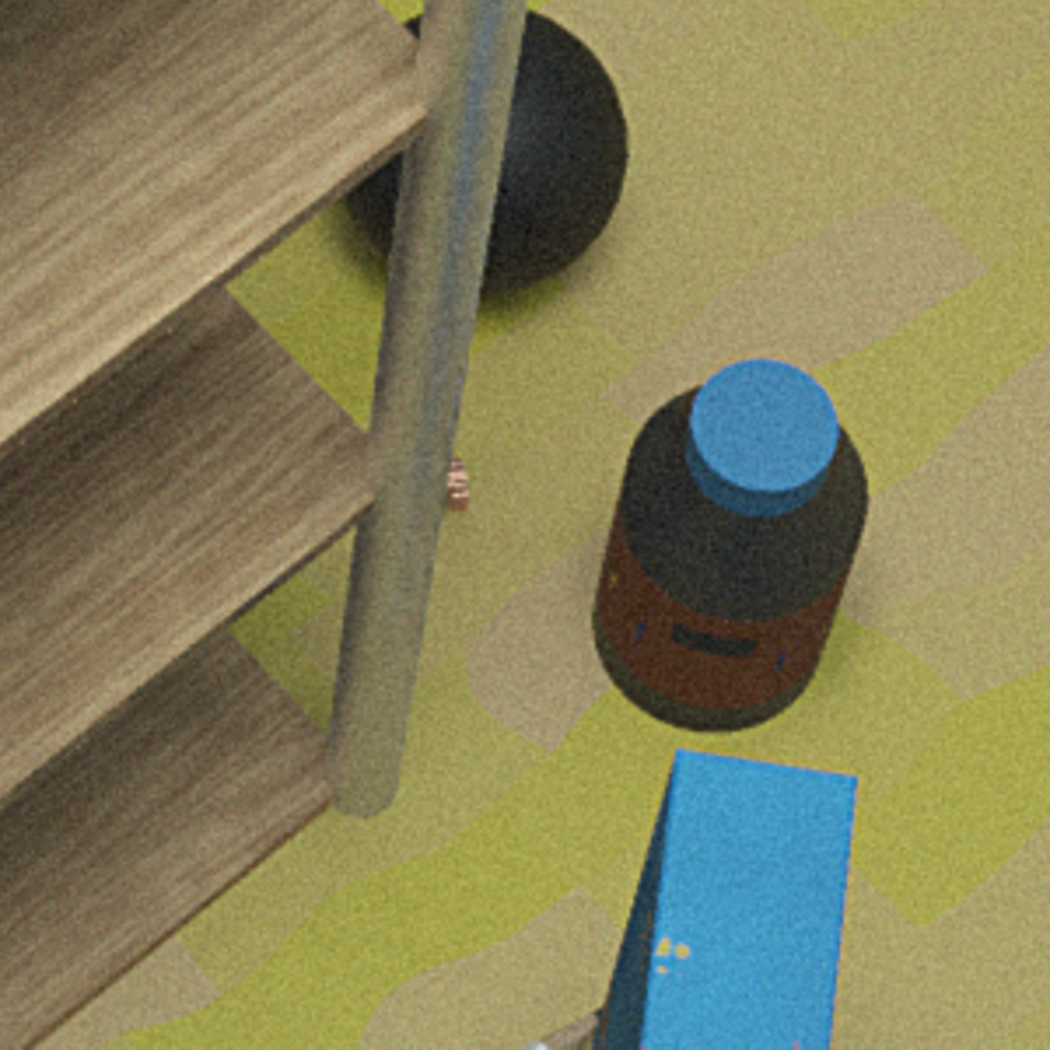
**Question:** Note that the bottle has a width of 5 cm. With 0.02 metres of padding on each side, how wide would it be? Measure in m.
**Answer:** 0.09 metres.

